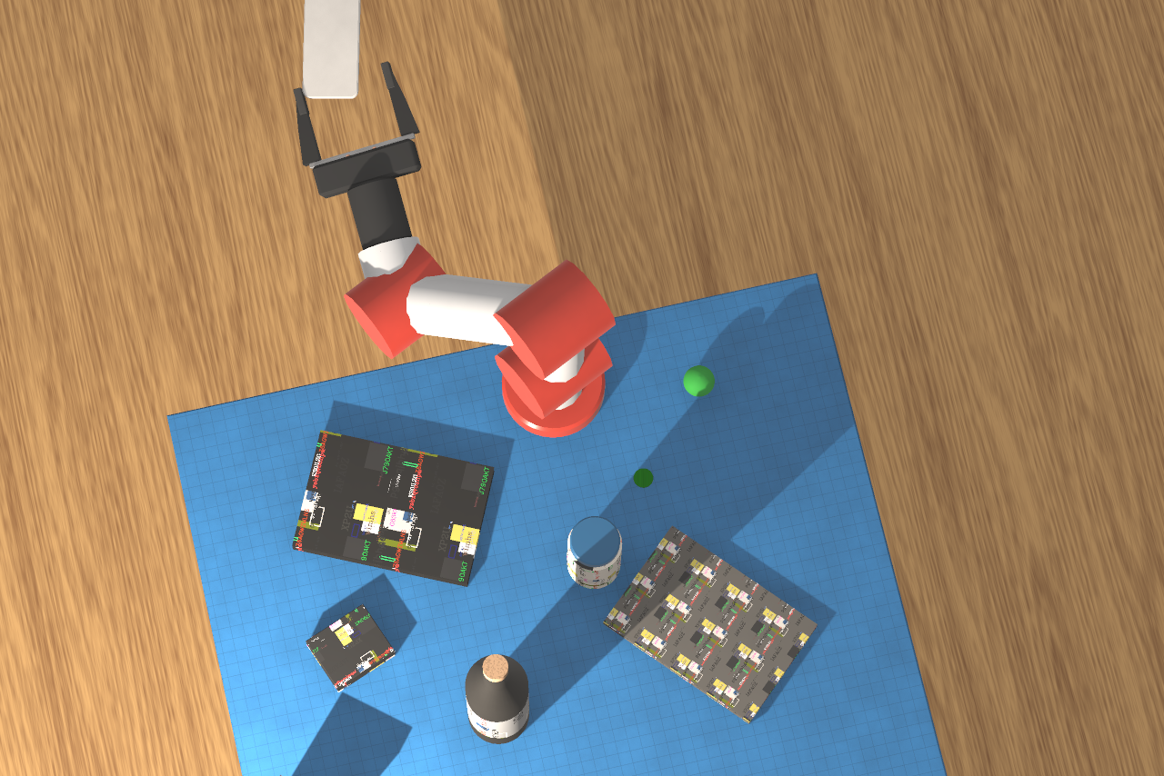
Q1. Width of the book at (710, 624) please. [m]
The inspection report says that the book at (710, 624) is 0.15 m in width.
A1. 0.15 m

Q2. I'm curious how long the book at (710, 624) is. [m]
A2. 0.22 m

